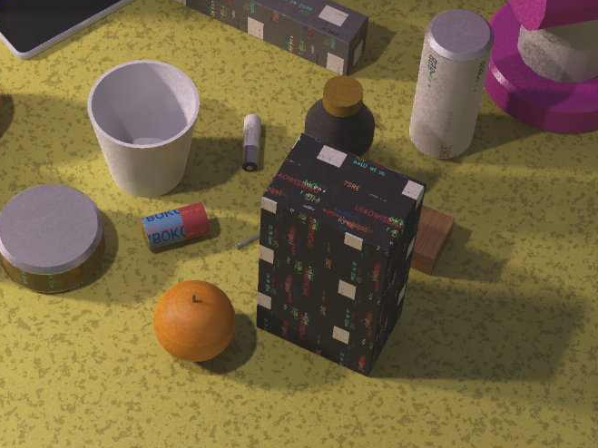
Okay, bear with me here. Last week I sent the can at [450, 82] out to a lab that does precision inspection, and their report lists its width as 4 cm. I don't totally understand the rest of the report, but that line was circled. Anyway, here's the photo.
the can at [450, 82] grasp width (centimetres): 4
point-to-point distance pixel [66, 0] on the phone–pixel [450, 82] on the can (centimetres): 28
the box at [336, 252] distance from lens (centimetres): 82
